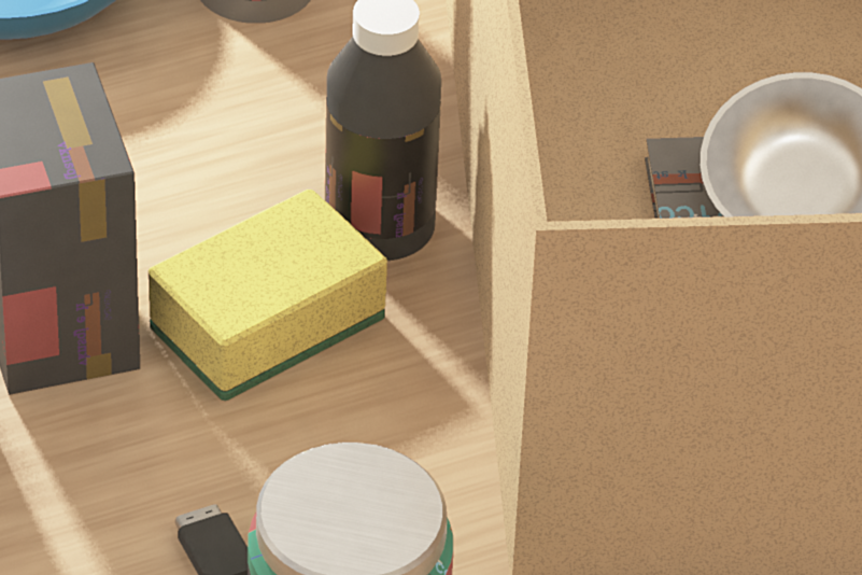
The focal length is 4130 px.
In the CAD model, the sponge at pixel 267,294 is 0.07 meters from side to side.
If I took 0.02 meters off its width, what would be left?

0.05 meters

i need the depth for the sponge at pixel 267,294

1.86 meters

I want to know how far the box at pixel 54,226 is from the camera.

1.8 meters

